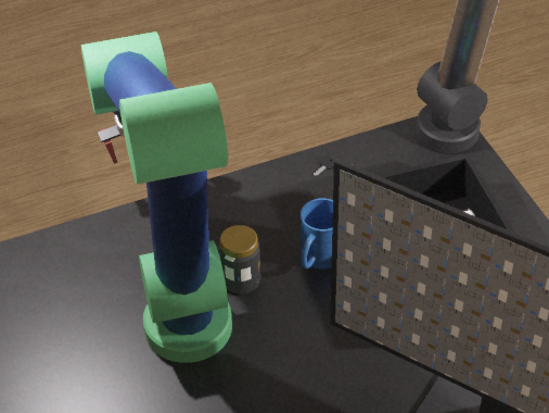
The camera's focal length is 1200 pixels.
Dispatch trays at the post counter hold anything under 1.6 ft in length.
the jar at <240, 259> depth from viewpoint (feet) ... 6.1
